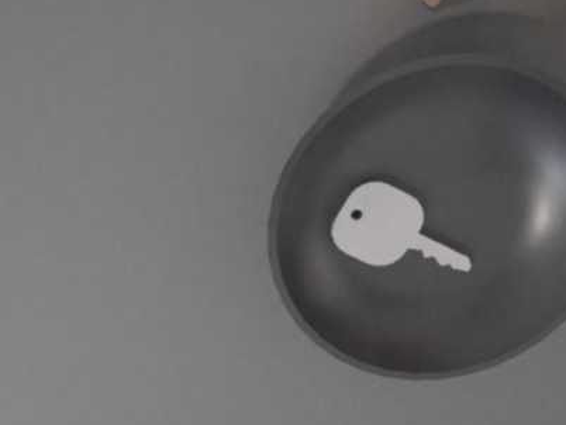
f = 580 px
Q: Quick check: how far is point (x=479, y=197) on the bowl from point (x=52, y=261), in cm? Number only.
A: 15.3
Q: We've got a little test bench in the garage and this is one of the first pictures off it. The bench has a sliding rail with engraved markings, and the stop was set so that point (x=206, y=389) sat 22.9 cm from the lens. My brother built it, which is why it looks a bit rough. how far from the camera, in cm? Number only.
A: 22.9
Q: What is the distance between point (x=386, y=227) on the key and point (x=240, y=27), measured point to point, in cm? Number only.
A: 8.3
